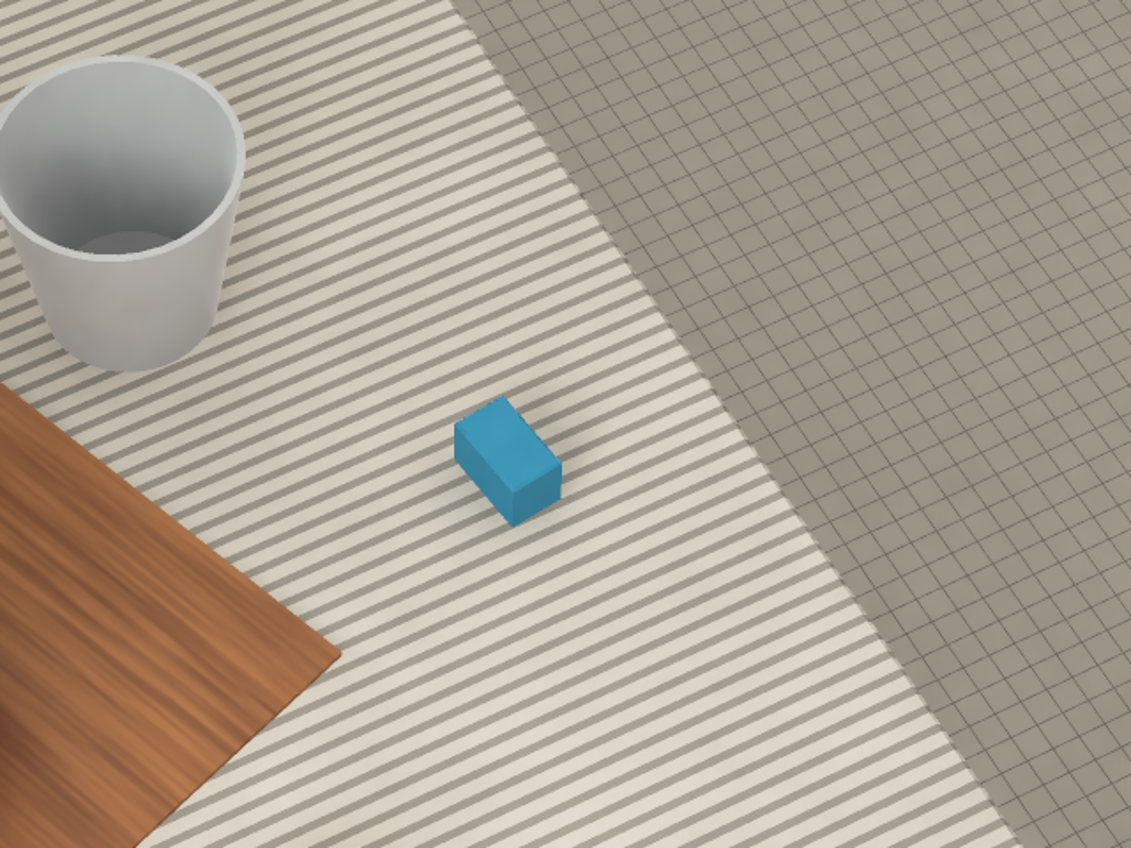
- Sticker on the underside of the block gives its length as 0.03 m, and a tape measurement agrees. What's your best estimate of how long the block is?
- 0.03 m.
